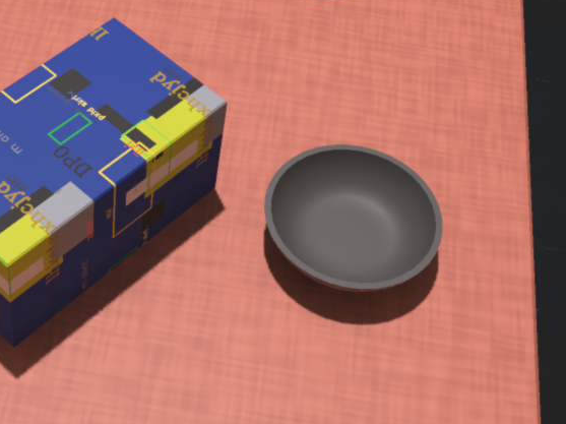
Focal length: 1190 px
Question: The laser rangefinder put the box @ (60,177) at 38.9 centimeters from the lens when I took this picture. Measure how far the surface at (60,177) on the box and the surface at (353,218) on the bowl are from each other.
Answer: about 11.9 centimeters

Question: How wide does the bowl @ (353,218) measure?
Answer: about 6.4 centimeters

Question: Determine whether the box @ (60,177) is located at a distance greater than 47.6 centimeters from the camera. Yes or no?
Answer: no

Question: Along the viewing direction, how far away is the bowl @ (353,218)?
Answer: about 44.4 centimeters

